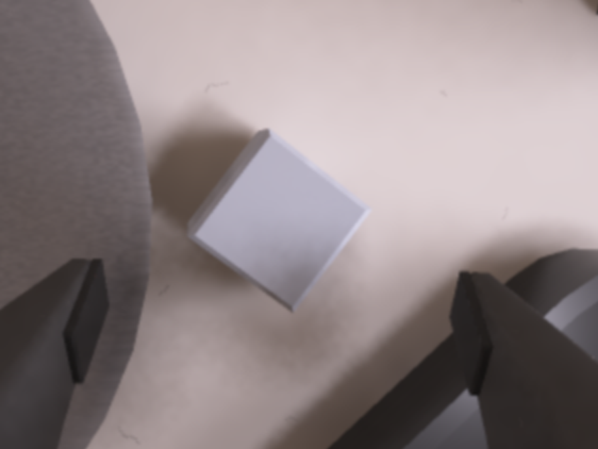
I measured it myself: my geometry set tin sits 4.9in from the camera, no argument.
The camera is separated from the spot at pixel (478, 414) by 7.3in.
